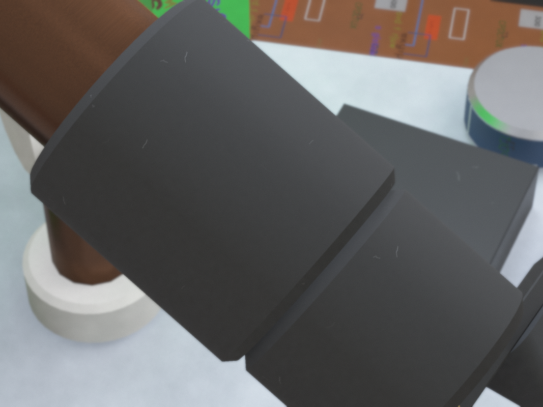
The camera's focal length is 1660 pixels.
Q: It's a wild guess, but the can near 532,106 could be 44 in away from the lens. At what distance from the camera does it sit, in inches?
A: 41.2 in.
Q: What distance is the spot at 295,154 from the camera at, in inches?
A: 17.2 in.
